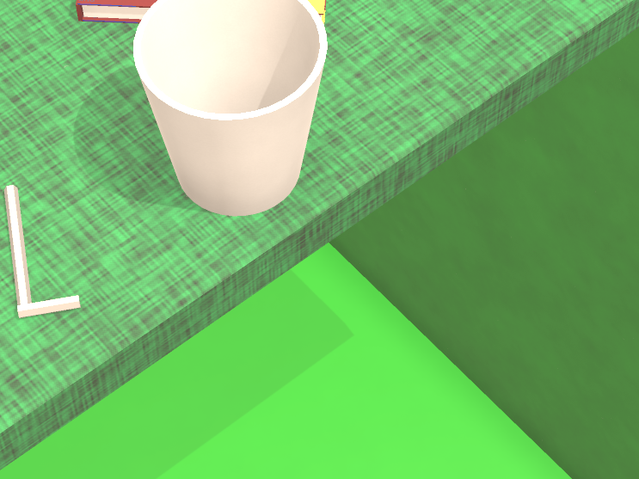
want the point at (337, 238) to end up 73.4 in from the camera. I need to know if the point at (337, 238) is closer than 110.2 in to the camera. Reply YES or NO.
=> YES
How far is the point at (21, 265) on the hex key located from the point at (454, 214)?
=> 33.8 in
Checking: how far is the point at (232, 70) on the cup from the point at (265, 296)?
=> 40.7 in
